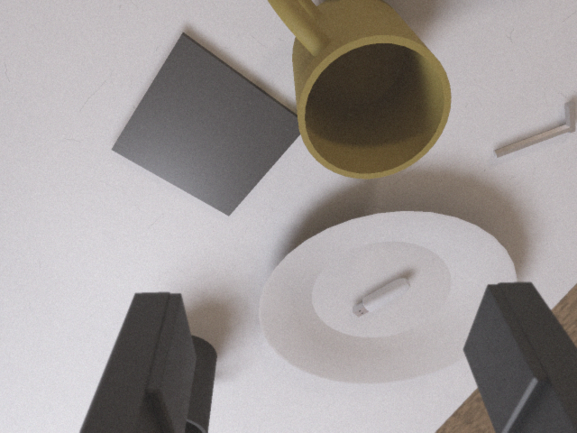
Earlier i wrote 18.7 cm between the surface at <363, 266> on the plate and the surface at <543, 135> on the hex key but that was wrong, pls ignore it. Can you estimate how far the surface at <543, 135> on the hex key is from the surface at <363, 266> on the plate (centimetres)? 15.4
